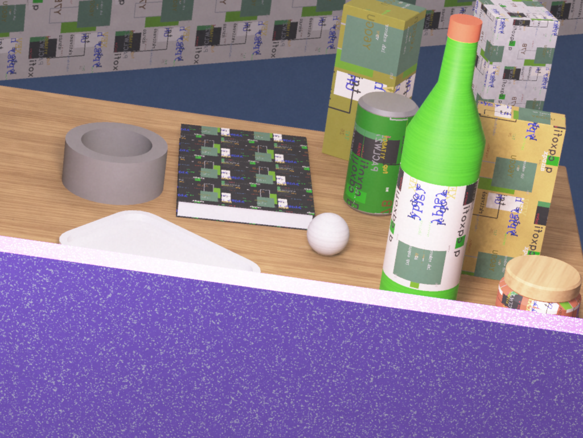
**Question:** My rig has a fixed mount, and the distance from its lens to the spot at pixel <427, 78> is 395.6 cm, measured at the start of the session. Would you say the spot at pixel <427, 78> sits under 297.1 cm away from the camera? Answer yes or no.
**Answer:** No.

